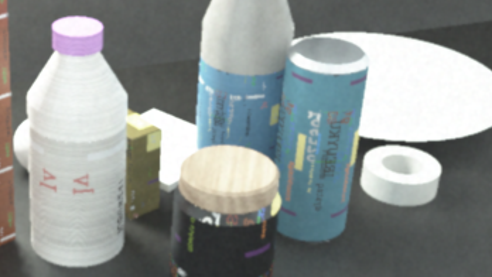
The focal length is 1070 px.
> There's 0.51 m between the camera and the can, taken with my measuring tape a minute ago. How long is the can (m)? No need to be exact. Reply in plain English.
It's 0.1 m long.
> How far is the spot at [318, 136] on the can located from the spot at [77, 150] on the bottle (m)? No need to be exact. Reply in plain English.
Straight line: 0.12 m.
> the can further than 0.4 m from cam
yes
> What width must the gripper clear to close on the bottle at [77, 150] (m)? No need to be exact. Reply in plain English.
0.04 m
